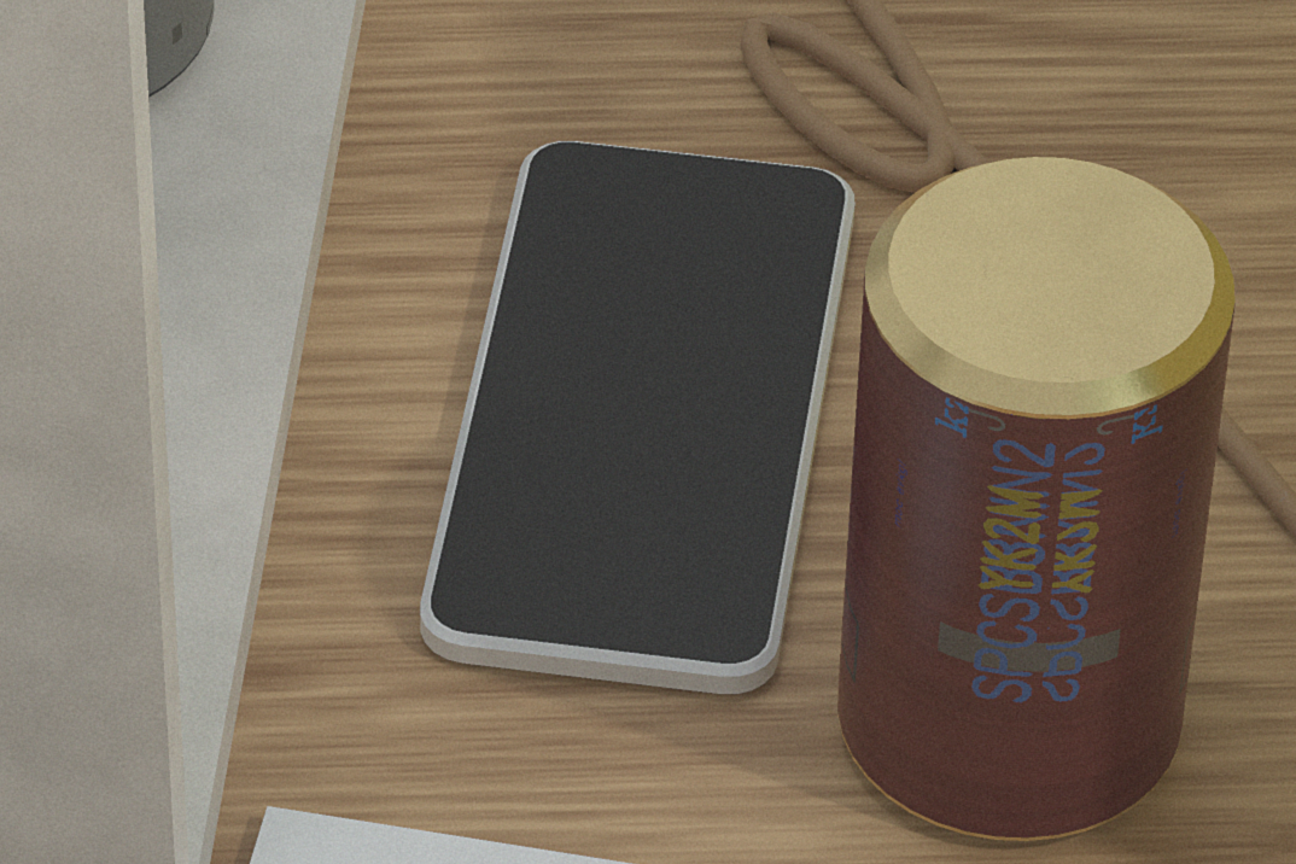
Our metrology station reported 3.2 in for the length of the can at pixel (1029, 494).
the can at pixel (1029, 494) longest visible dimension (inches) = 3.2
